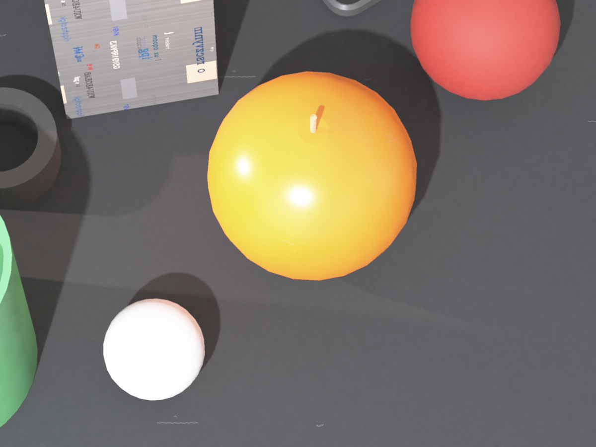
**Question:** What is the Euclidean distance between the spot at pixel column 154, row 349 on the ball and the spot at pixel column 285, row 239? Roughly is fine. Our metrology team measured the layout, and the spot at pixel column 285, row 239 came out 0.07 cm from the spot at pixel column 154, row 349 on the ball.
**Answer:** 0.07 cm can't be right. It looks like about 0.07 metres.

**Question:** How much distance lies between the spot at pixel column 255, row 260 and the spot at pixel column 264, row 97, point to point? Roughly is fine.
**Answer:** 0.07 metres

